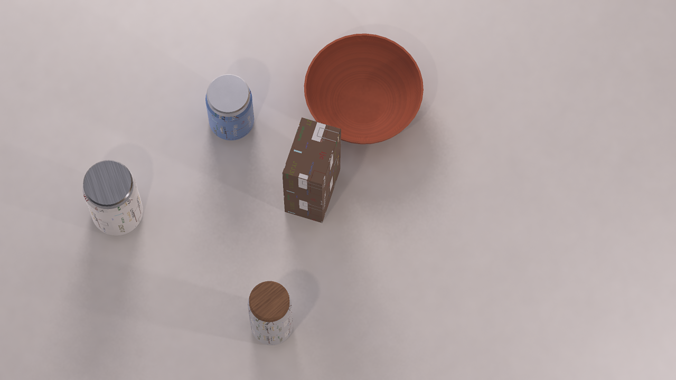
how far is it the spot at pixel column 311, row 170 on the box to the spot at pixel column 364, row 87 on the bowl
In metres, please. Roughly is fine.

Approximately 0.3 m.

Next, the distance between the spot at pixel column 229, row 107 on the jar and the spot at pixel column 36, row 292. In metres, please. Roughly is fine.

Approximately 0.4 m.

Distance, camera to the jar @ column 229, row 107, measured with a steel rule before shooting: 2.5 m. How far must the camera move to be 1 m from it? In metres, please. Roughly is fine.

1.5 m.

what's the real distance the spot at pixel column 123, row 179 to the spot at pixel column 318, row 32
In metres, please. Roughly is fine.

Approximately 0.4 m.

